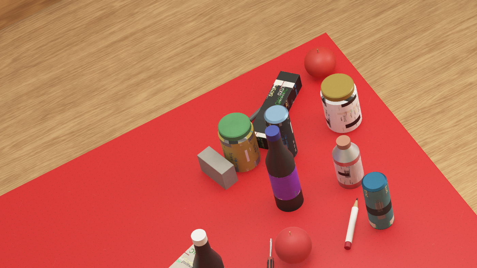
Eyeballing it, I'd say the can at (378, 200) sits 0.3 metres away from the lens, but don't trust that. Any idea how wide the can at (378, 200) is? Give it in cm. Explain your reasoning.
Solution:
Depth ≈ 374.4 cm
Opposite edges: (365, 203), (390, 198)
Apparent size = √((390 − 365)² + (203 − 198)²) = 25 px
Focal length ≈ 1830 px
Real size = depth × apparent size ÷ focal length = 374.4 × 25 ÷ 1830 = 5.1 cm
